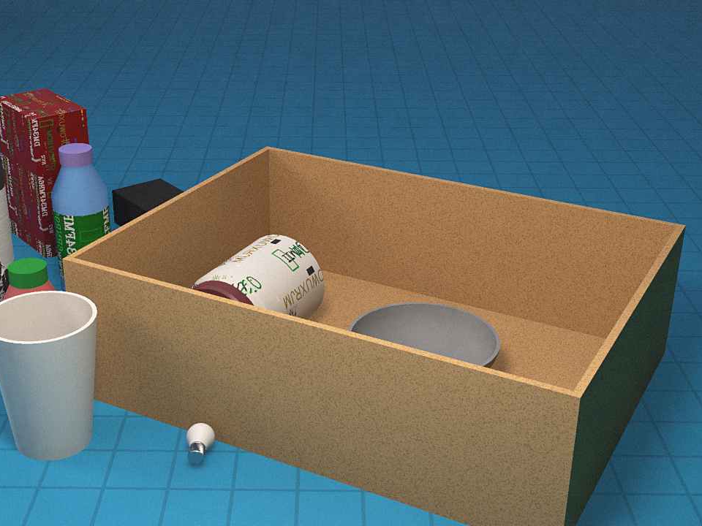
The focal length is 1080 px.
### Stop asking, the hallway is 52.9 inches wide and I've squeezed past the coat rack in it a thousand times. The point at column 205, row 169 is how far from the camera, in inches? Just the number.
52.6

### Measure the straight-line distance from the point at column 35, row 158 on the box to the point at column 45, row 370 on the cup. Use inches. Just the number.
14.5

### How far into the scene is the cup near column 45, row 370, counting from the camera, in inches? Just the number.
29

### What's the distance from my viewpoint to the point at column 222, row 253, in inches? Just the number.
39.7

